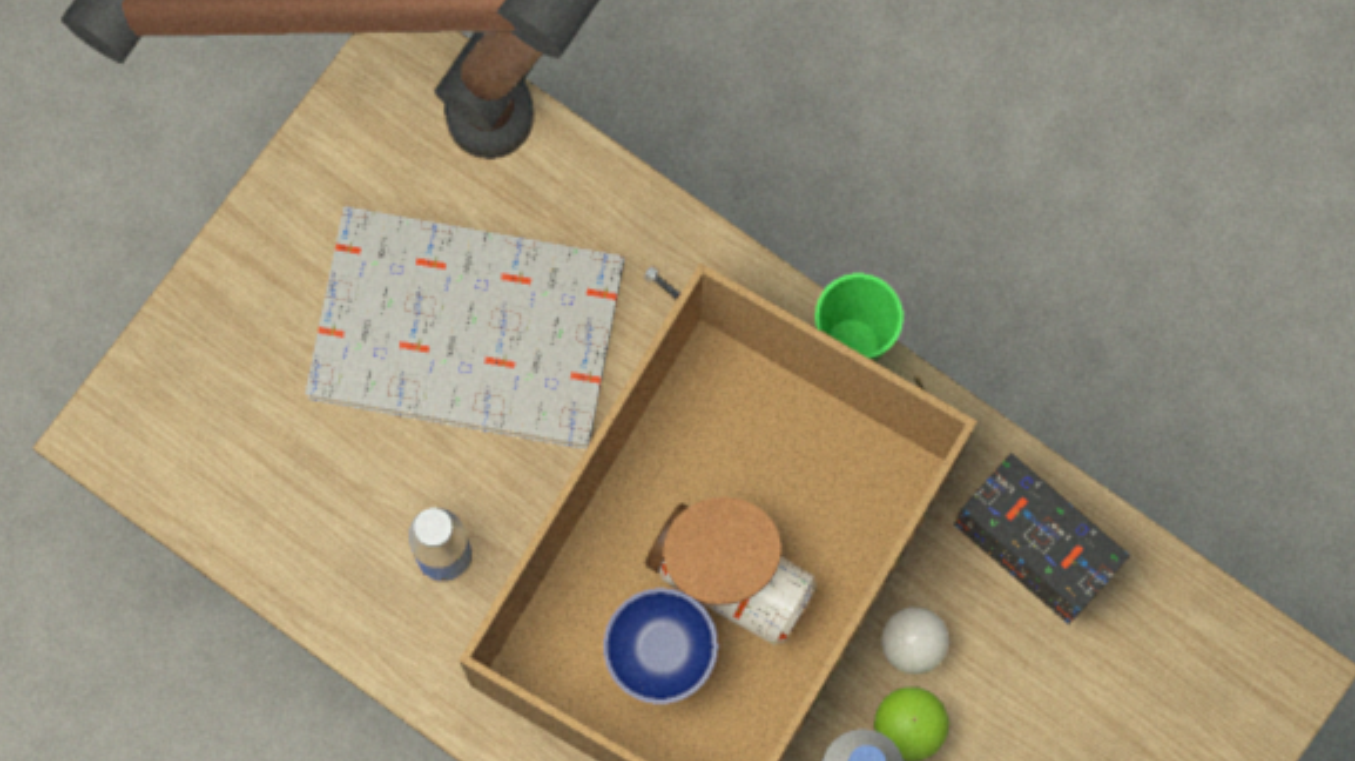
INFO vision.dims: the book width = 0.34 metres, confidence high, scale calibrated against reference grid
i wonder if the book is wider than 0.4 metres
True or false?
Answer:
false
